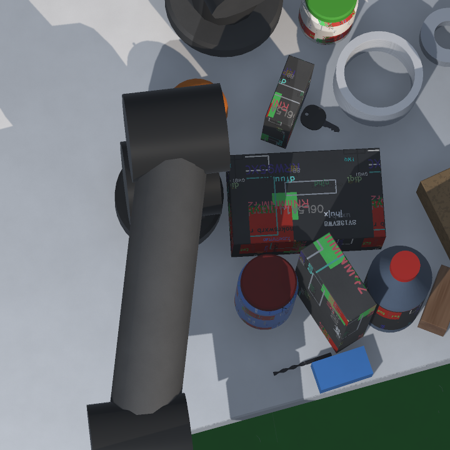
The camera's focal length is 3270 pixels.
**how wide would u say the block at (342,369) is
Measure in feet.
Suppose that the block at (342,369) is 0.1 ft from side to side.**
0.1

